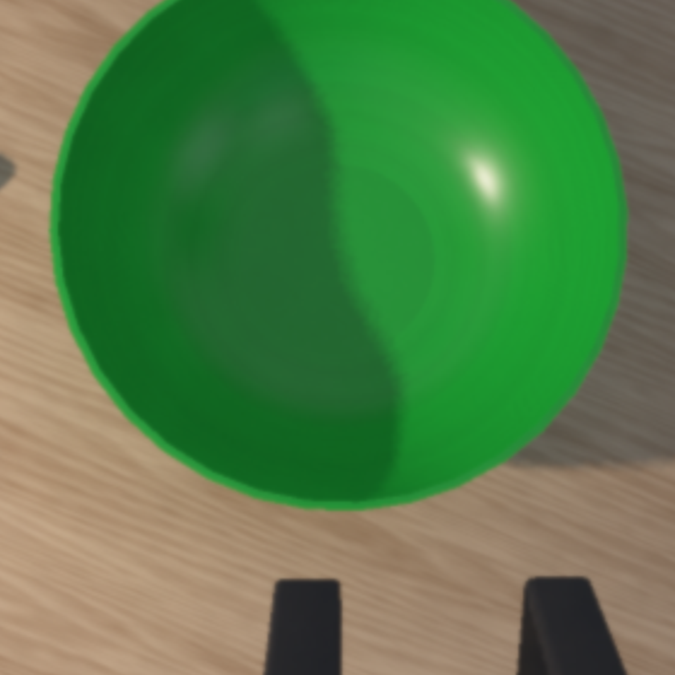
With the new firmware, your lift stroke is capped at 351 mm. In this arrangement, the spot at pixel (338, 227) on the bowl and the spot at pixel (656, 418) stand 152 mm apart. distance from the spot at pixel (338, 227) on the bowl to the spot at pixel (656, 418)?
152 mm

